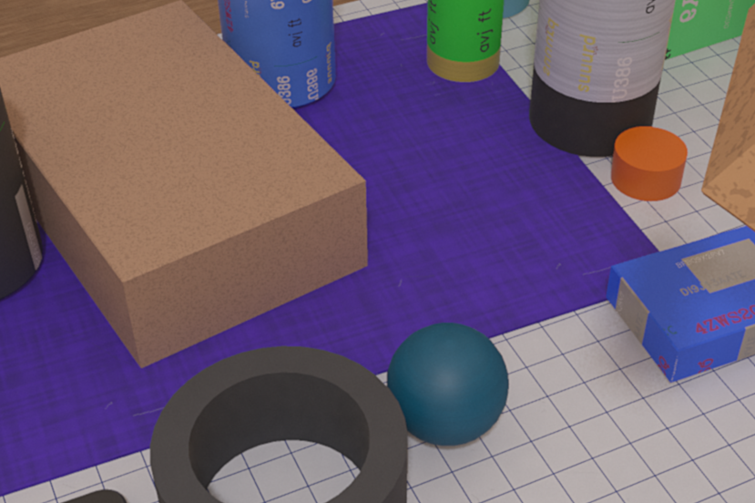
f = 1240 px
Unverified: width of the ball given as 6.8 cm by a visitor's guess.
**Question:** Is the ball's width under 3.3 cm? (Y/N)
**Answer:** N

